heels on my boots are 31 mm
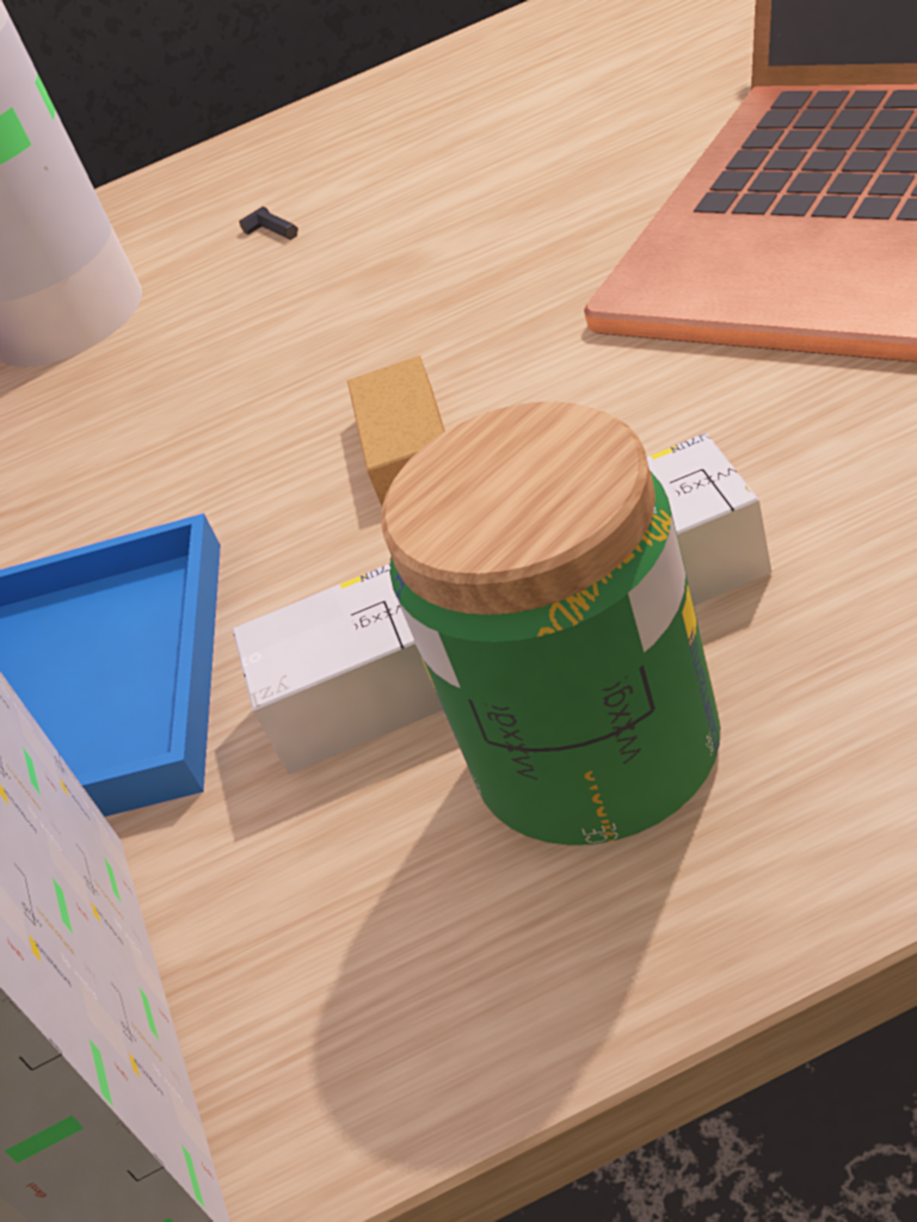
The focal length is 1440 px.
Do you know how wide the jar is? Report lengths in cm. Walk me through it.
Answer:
Depth ≈ 40.6 cm
Edges: (420, 656), (690, 593)
Size in the image = √((690 - 420)² + (656 - 593)²) = 277 px
Real size = depth · size in the image / focal length = 40.6 · 277 / 1440 = 7.8 cm
